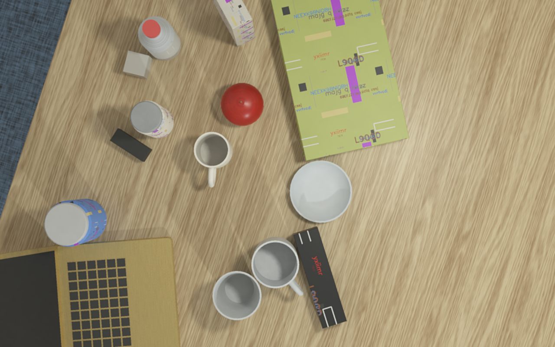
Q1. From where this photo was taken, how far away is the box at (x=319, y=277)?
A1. 144 centimetres

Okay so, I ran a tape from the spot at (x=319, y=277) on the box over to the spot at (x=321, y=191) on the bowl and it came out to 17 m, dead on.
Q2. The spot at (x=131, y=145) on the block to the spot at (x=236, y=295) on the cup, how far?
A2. 35 centimetres

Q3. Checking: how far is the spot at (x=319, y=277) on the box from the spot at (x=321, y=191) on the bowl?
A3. 17 m can't be right. It looks like about 17 centimetres.

